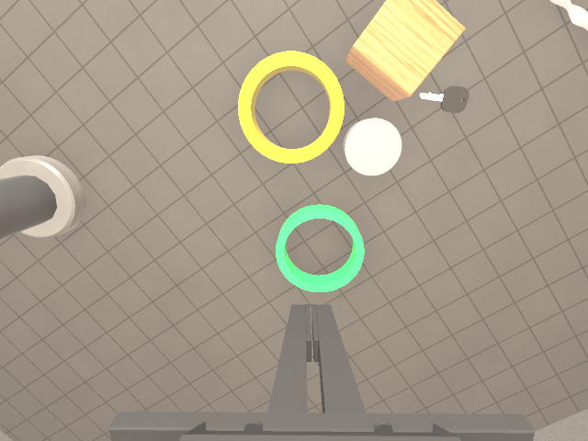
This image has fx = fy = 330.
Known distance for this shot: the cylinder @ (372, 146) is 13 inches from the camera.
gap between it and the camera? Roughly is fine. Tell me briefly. No need to estimate: it's 13 inches.
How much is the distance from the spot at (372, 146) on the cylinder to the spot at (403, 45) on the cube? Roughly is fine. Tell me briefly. 4 inches
